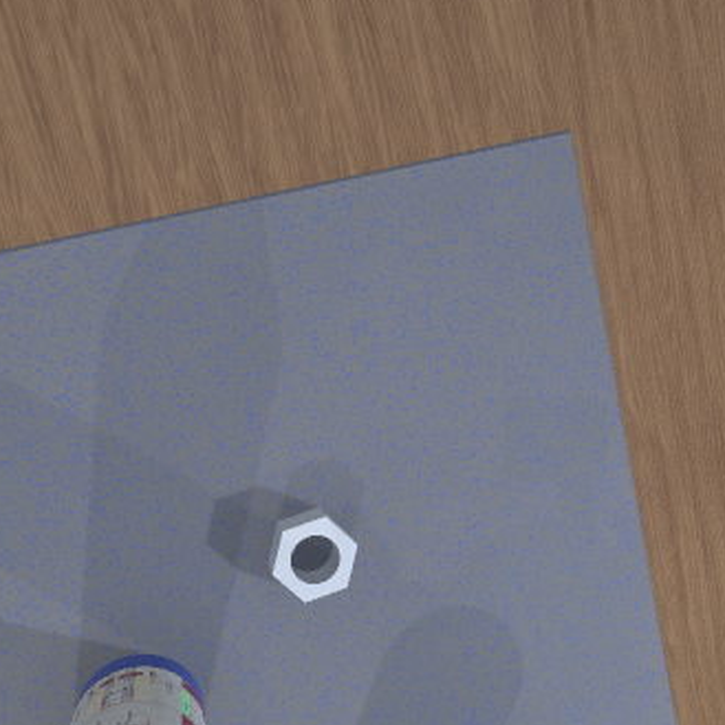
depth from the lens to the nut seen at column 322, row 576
15.3 inches

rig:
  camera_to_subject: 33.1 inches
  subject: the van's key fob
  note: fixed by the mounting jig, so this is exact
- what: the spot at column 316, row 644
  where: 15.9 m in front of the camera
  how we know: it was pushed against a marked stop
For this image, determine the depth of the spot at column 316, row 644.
Roughly 15.9 inches. The 15.9 m figure must have the wrong number or unit.

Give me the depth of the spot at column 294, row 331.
15.5 inches

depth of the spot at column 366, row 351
15.8 inches

